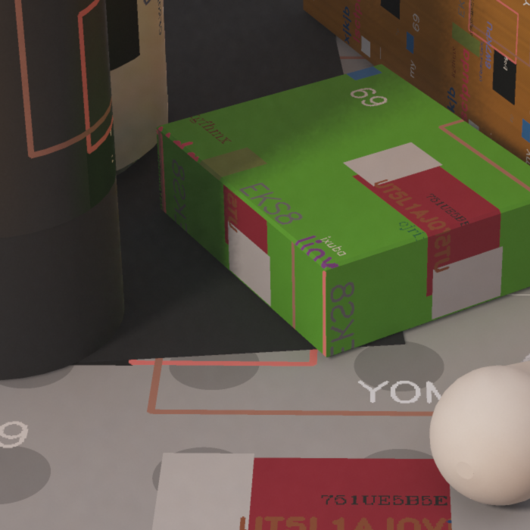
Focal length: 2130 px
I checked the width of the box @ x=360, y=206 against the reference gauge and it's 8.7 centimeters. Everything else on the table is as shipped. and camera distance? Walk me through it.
Physical size = 8.7 cm (your figure)
Edge pixels: (208, 251), (526, 162)
Size in pixels = √((526 − 208)² + (251 − 162)²) = 330 px
Depth = focal length × physical size / size in pixels = 2130 × 8.7 / 330 = 56.2 cm
